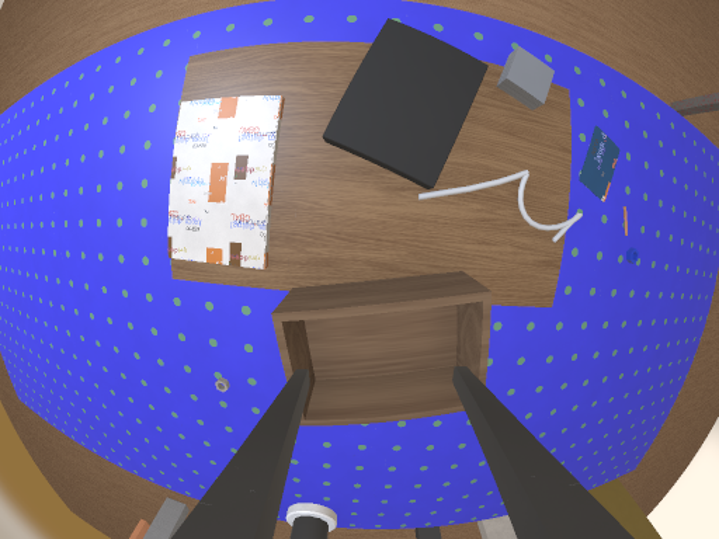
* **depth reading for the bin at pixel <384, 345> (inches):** 12.3
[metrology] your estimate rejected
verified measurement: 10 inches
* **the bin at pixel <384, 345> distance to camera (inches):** 10
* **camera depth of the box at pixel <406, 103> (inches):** 7.6
